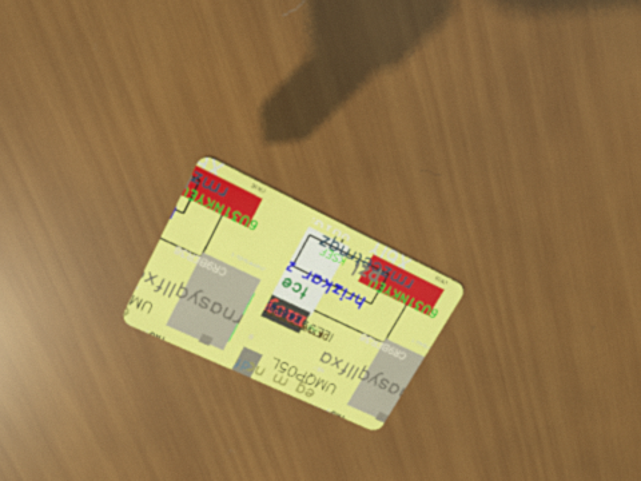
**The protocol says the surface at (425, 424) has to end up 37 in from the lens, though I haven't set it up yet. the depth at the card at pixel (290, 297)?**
roughly 7.1 in

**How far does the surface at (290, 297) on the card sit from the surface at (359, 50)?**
roughly 2.8 in

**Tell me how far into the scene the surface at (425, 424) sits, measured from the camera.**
roughly 7.8 in

